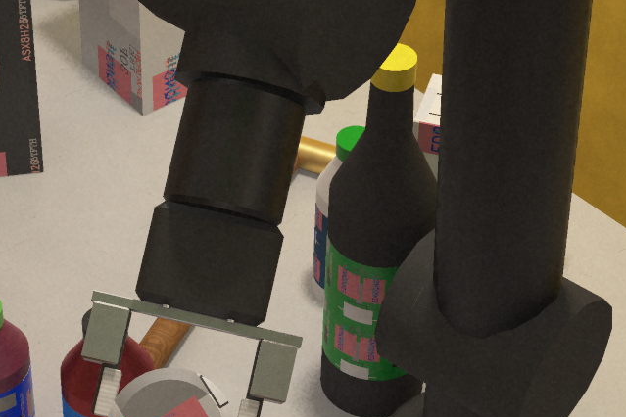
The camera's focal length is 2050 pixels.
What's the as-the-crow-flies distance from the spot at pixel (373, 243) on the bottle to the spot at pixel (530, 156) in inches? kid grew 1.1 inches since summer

Approximately 8.7 inches

